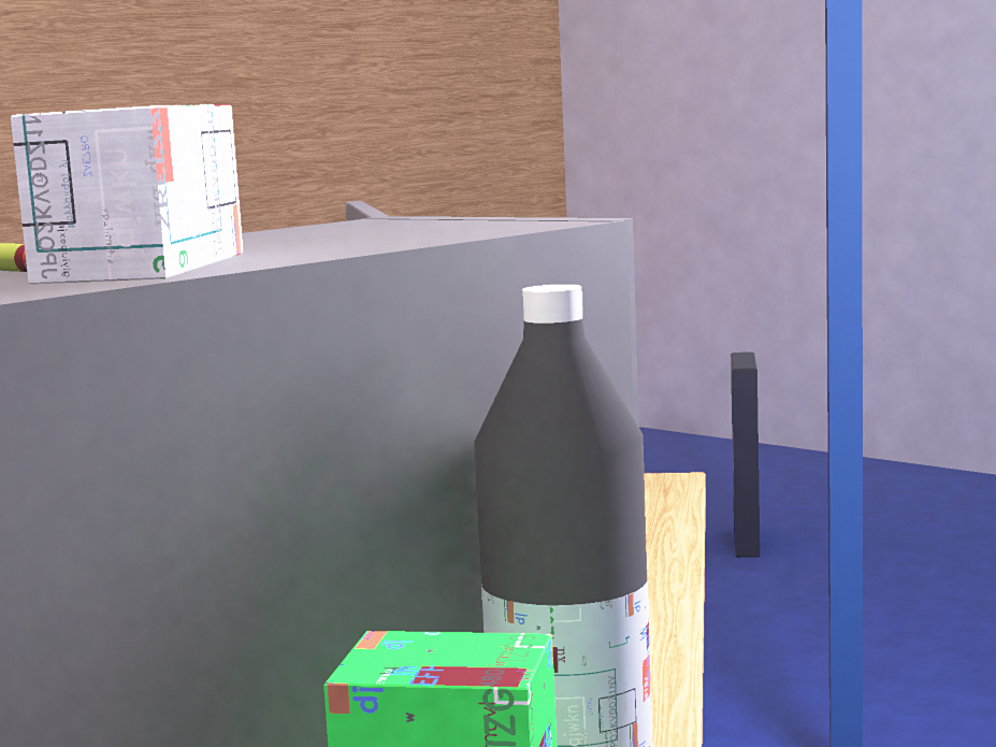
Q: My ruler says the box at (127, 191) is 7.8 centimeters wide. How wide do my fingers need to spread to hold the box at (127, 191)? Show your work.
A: Actual span ≈ 7.8 cm (as stated)
There's nothing to calculate: the width is 7.8 cm.
